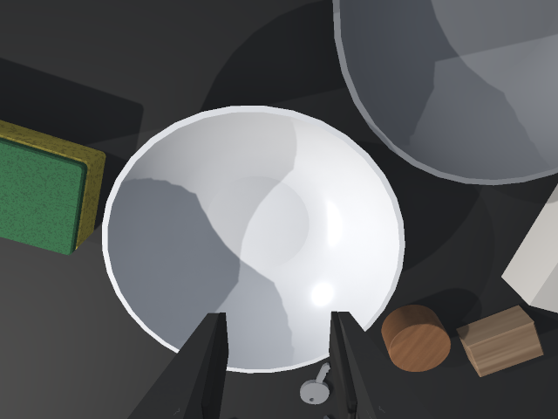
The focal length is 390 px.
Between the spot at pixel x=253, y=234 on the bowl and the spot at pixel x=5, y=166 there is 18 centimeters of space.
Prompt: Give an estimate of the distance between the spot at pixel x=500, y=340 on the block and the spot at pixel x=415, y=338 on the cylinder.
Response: Approx. 7.6 centimeters

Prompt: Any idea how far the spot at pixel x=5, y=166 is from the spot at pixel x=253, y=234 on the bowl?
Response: 18 centimeters

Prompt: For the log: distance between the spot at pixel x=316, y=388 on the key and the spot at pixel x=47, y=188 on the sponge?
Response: Approx. 30 centimeters

